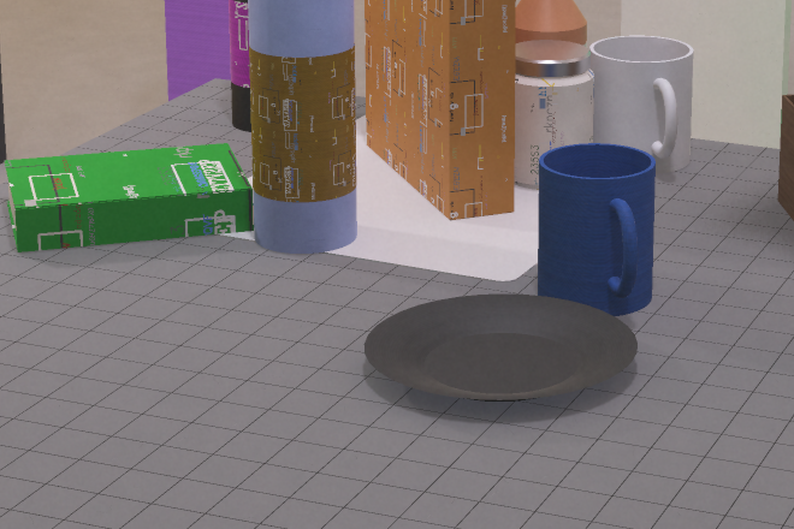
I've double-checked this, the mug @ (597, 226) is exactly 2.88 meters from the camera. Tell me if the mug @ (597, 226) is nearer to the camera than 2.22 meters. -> No.
